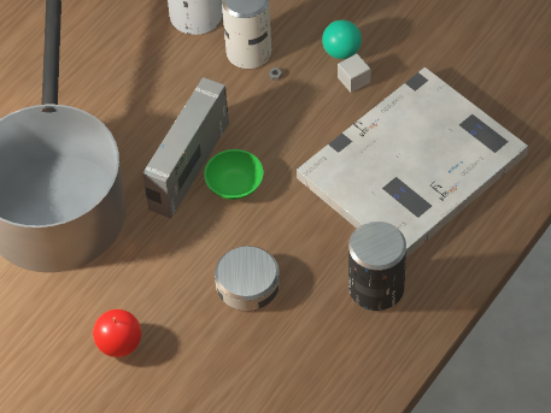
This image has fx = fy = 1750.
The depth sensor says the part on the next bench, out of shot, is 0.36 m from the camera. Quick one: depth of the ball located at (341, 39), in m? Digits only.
2.49
